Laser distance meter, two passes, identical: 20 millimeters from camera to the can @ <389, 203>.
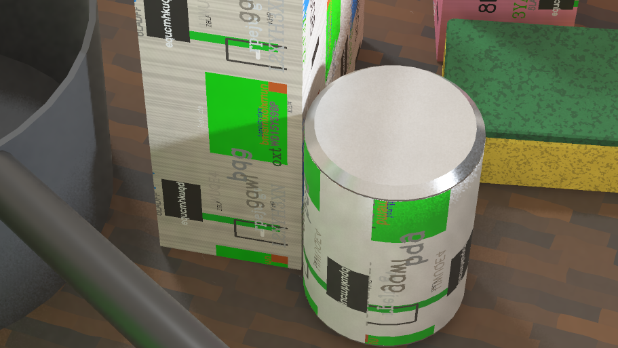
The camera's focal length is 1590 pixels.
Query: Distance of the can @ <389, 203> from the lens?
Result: I think there's been a mix-up: it looks like 625 millimeters, not 20 millimeters.
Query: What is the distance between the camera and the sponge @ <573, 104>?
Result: 749 millimeters
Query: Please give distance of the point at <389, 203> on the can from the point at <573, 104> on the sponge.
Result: 161 millimeters
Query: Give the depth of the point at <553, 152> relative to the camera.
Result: 745 millimeters
